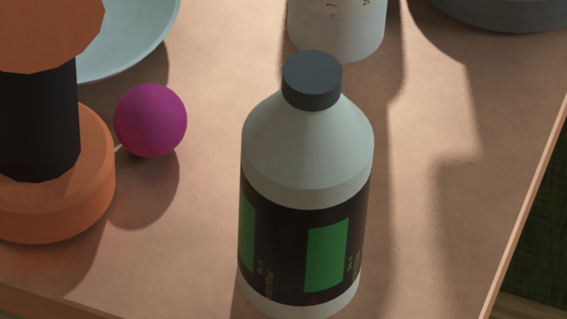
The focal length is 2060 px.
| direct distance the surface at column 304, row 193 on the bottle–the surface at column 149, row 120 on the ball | 16 cm |
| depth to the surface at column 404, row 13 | 128 cm |
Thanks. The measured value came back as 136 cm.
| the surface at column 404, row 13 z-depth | 136 cm |
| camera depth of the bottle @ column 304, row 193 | 111 cm |
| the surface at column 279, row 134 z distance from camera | 110 cm |
